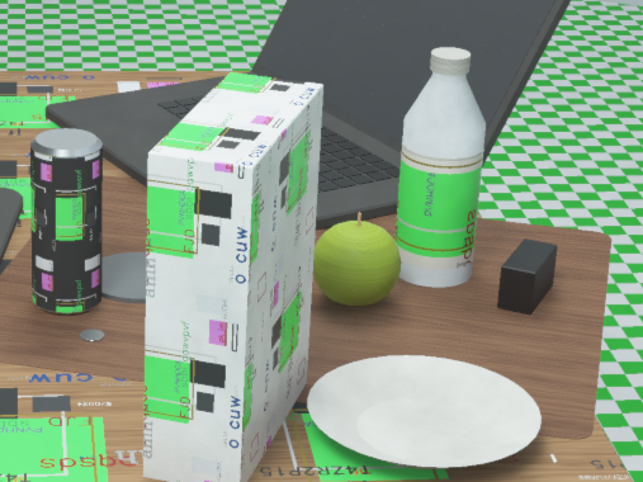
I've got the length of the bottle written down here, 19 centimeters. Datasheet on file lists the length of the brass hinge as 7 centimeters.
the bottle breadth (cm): 6
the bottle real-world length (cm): 19
